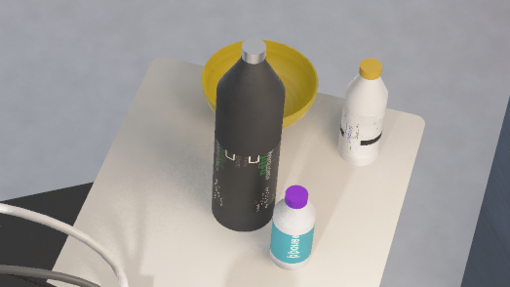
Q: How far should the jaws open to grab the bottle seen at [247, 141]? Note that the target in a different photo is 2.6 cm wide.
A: ~9 cm
